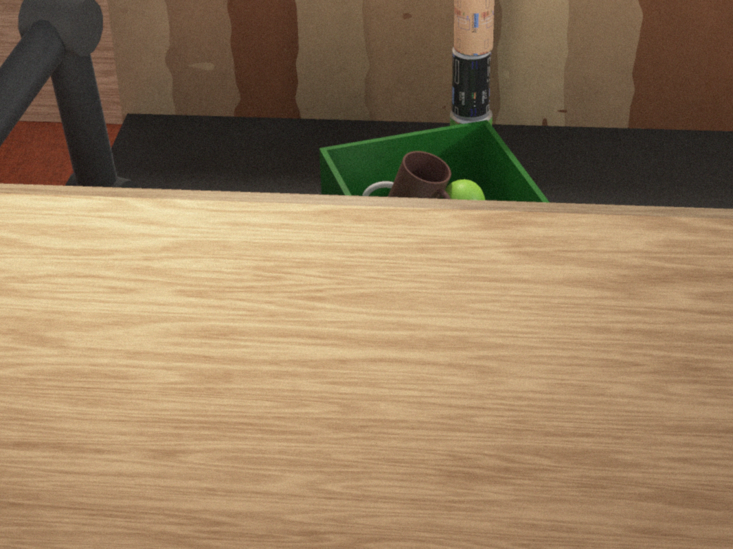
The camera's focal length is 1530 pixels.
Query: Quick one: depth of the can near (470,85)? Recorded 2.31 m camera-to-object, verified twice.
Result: 2.31 m
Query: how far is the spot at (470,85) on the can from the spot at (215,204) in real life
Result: 0.9 m
